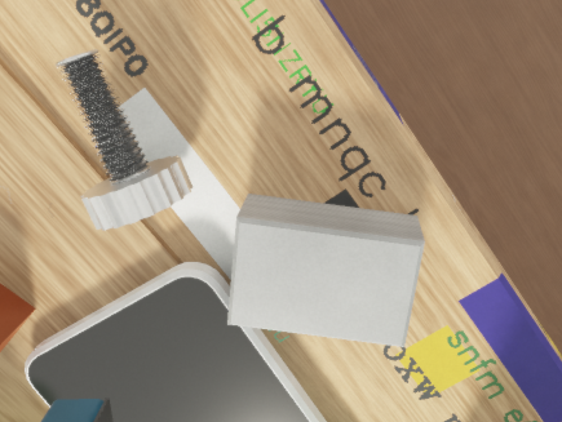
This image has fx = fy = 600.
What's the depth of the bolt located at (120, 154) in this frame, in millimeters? 163
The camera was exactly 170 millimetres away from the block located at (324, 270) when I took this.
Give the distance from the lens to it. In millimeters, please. 170
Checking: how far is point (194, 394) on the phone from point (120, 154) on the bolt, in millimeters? 86
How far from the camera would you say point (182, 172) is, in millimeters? 169
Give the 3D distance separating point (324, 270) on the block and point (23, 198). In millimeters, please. 98
